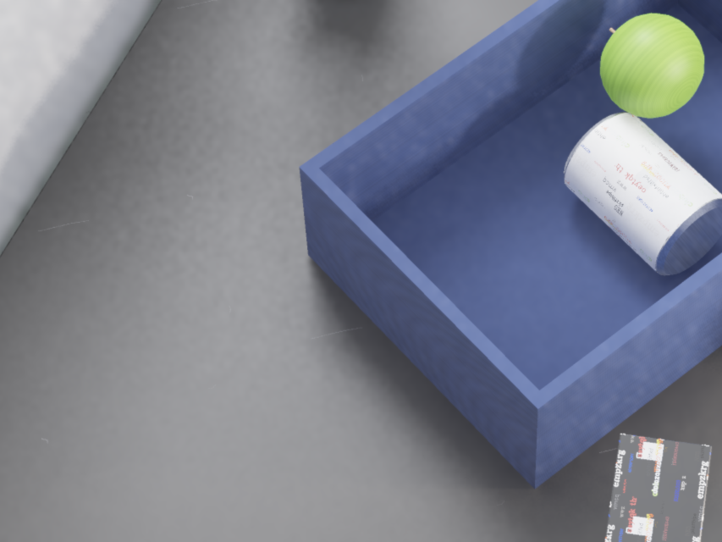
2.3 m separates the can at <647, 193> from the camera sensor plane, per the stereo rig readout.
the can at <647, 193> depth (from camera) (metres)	2.3
